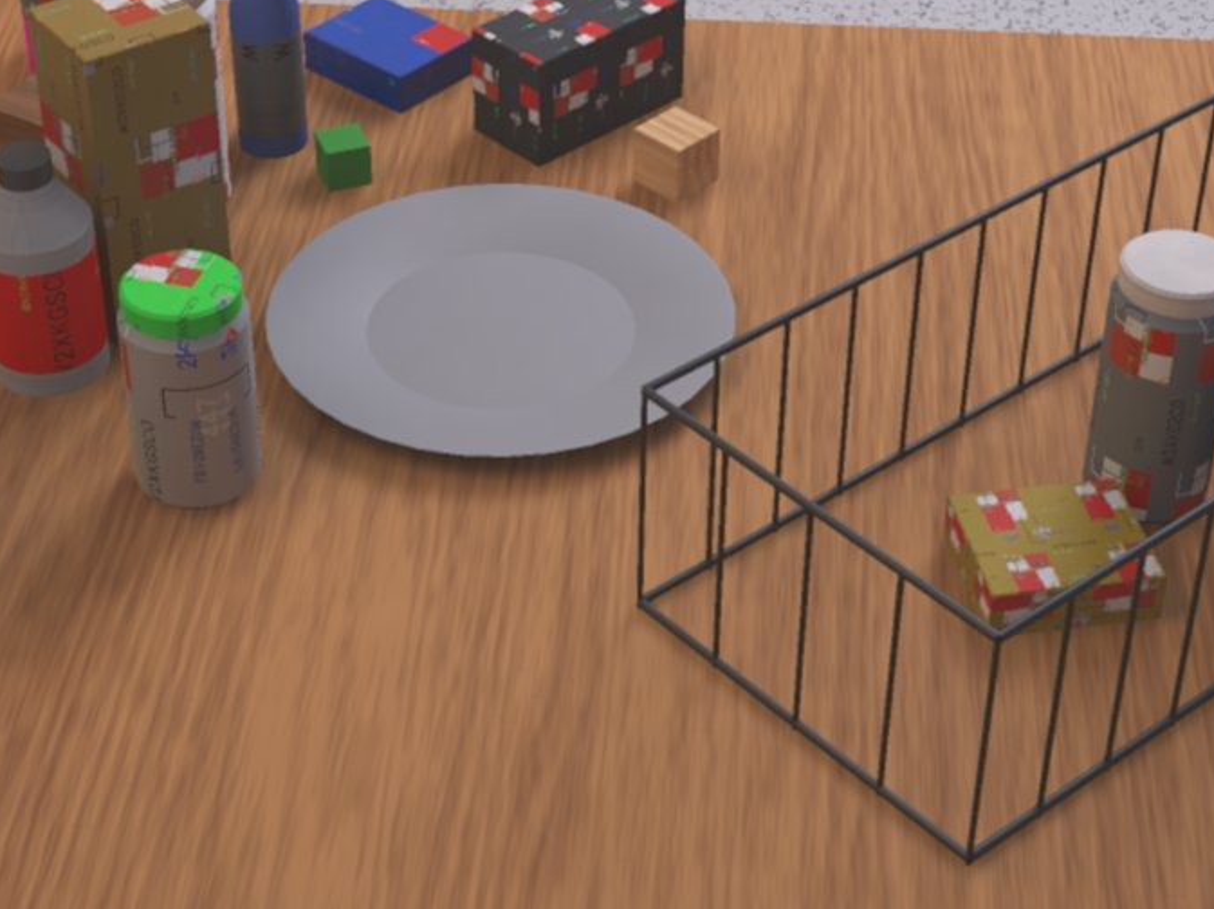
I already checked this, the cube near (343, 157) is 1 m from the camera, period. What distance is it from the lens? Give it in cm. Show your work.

Distance ≈ 100.0 cm (given)
Answer: 100.0 cm
